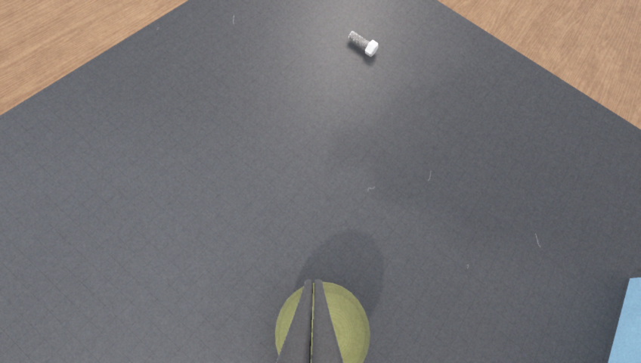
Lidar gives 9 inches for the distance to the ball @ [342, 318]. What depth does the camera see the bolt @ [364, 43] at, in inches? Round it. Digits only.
17
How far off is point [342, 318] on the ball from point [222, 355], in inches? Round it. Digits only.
5
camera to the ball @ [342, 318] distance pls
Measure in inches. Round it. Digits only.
9
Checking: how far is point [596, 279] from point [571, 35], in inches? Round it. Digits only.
92
